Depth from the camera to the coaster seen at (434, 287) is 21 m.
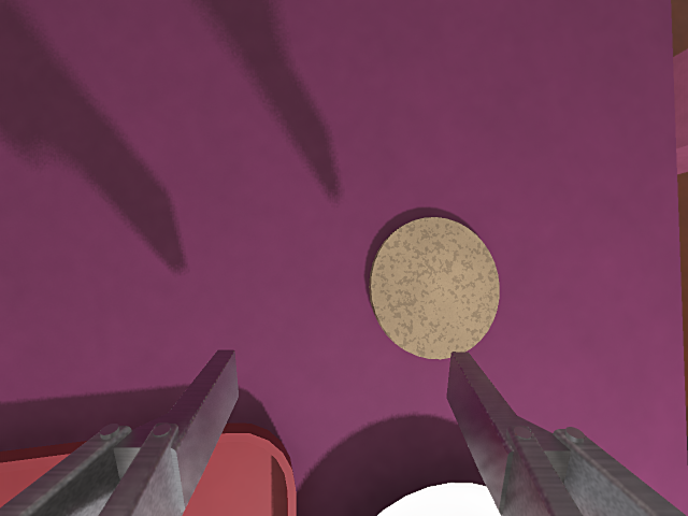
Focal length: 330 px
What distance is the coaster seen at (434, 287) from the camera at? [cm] That 21 m doesn't fit this picture. I'd estimate 21 cm.
